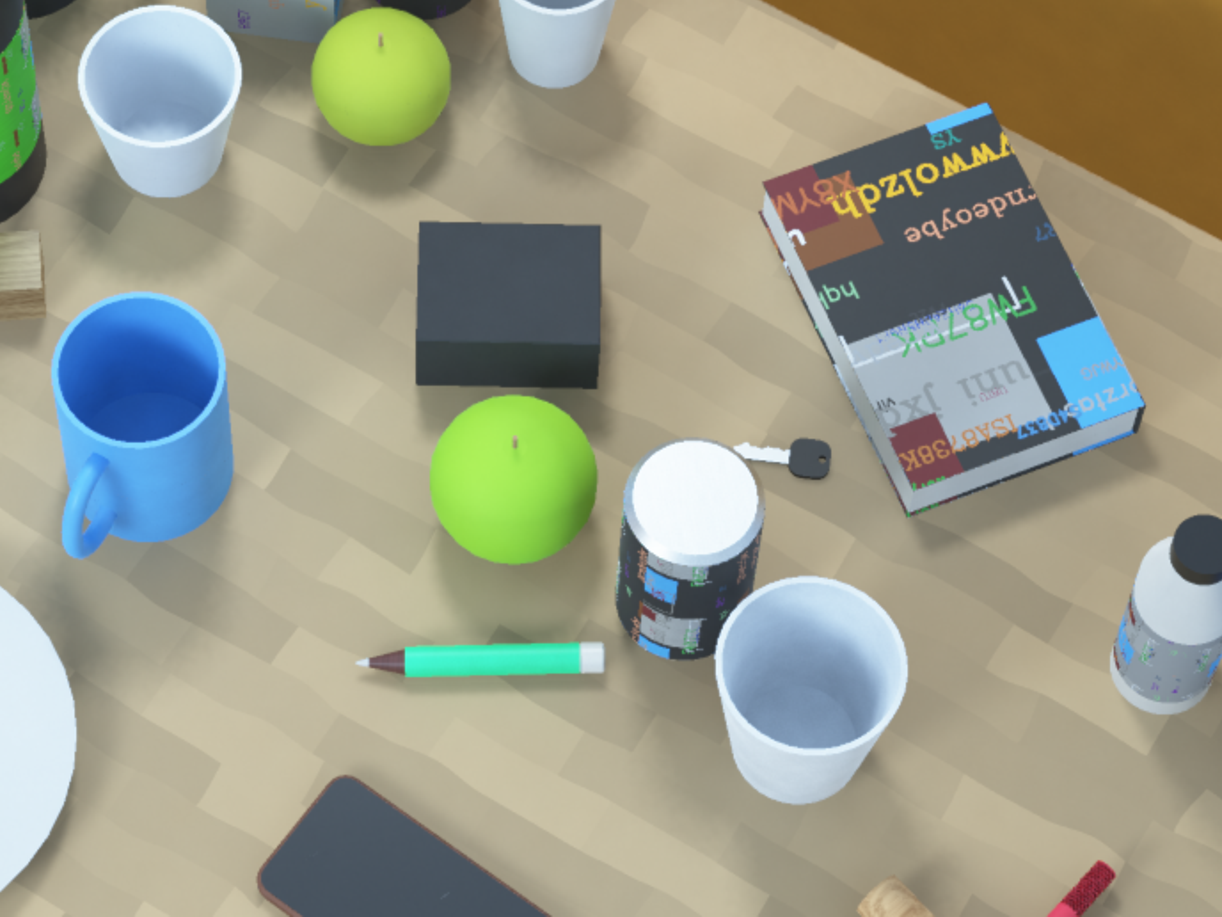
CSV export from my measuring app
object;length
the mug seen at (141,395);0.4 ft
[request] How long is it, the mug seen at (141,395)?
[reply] 0.4 ft
